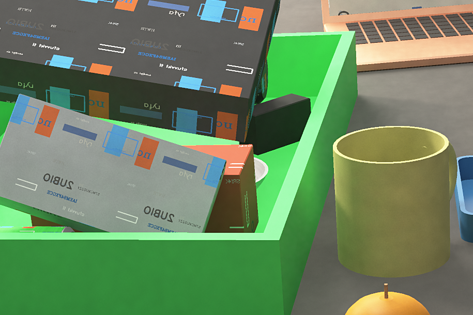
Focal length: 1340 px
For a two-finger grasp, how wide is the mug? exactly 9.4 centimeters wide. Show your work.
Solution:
Real size = 9.4 cm (as stated)
There's nothing to calculate: the width is 9.4 cm.
